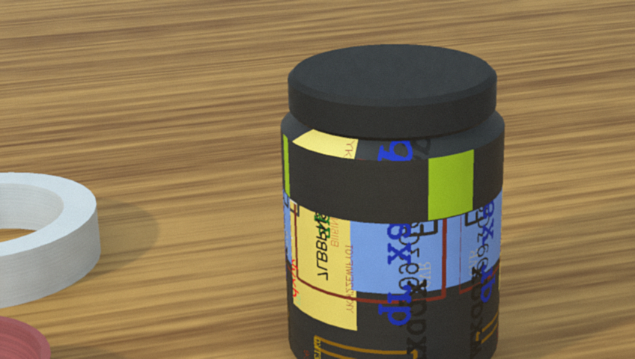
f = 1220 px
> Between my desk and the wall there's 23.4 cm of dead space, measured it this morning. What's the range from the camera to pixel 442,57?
About 45.1 cm.
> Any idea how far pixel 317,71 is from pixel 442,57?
About 4.9 cm.
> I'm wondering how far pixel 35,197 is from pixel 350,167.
About 23.3 cm.
